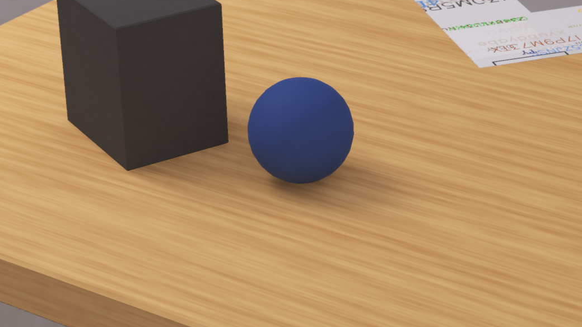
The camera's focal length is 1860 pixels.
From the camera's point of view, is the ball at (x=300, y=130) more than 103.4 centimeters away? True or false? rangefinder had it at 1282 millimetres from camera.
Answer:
true
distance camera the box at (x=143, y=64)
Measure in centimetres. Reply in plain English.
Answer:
132.6 centimeters from the camera.
